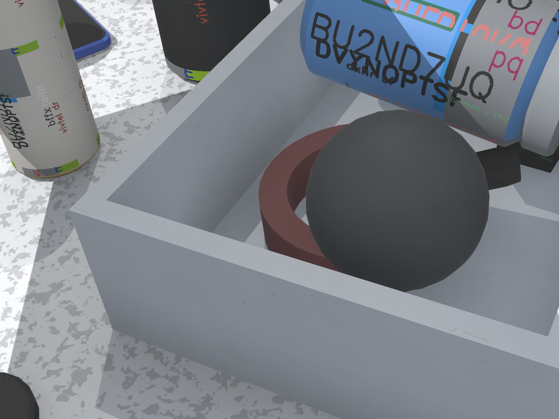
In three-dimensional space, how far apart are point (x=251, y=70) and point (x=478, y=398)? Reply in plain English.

roughly 20.7 cm

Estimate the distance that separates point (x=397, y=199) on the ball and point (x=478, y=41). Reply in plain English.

Straight line: 8.2 cm.

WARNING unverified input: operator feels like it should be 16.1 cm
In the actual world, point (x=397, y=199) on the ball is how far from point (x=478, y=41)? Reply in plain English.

Close to 8.2 cm.

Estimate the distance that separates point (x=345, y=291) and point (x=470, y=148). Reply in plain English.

About 8.2 cm, straight-line.

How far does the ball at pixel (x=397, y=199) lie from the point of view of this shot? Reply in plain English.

About 29.3 cm.

